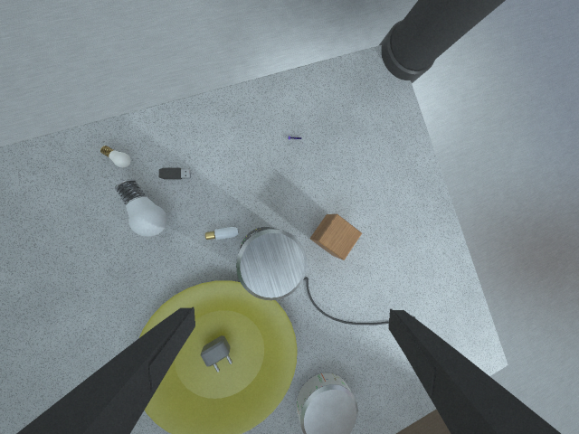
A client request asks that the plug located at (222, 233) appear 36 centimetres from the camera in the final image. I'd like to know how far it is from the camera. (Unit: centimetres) 32.2
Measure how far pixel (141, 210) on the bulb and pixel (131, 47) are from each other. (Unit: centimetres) 103.2
